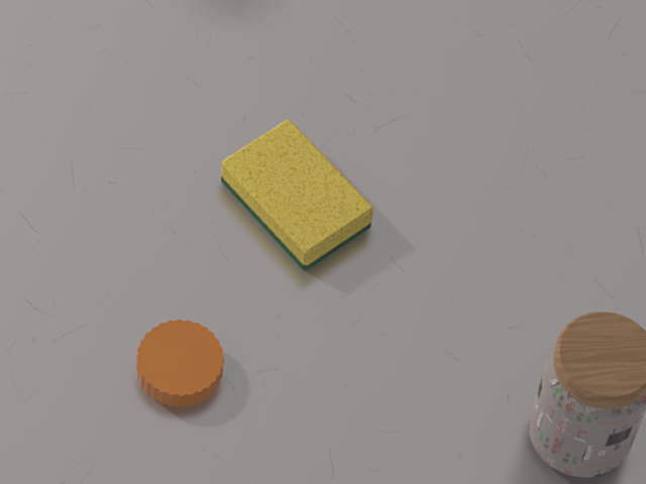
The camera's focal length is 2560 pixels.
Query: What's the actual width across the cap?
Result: roughly 0.06 m
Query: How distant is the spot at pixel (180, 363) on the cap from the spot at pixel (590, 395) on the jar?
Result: roughly 0.28 m
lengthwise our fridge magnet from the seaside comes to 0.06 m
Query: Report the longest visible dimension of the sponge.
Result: roughly 0.1 m
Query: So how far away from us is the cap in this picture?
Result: roughly 1.67 m
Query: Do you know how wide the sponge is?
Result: roughly 0.06 m
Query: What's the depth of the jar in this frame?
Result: roughly 1.58 m
